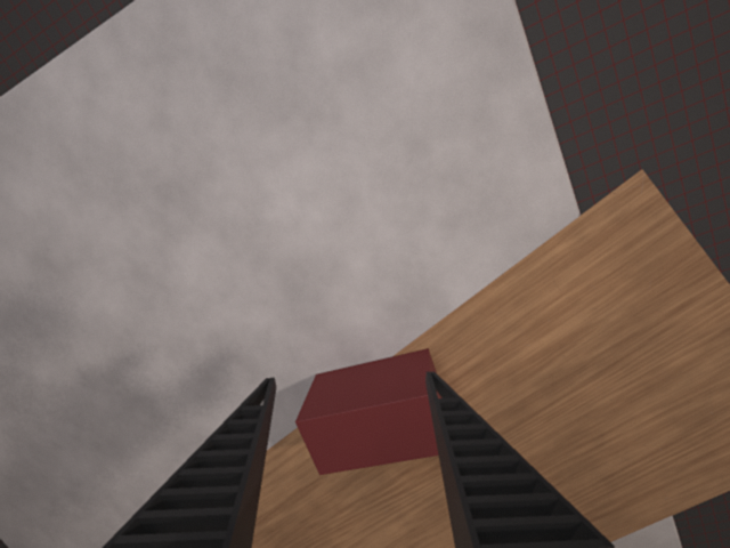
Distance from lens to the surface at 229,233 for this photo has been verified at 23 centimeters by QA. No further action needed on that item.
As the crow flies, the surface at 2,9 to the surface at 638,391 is 107.8 centimeters.
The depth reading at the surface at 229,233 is 23 centimeters.
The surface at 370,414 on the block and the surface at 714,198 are 74.8 centimeters apart.
